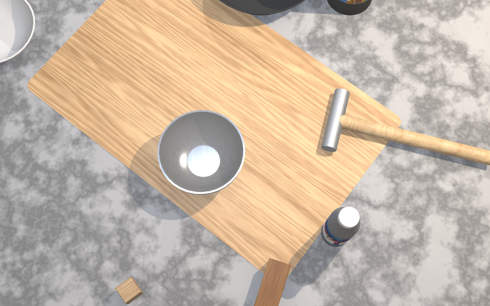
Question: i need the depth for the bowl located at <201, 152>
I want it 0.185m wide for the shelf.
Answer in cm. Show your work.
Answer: Physical size: about 14.3 cm
Opposite edges: (165, 128), (236, 175)
Apparent size = sqrt((236 - 165)^2 + (175 - 128)^2) = 85 px
Focal length: about 610 px
Depth = focal length * physical size / apparent size = 610 * 14.3 / 85 = 102.6 cm
